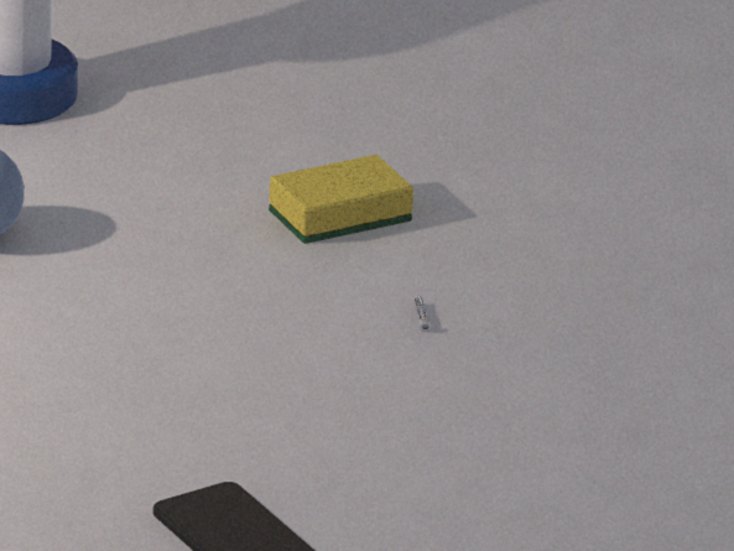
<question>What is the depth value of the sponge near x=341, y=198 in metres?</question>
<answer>4.01 metres.</answer>
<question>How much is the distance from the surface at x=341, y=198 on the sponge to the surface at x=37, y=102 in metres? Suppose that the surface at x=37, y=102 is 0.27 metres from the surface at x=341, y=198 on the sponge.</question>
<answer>0.27 metres.</answer>
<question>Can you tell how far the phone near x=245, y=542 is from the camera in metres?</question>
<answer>3.32 metres.</answer>
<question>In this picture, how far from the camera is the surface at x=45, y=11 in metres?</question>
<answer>3.83 metres.</answer>
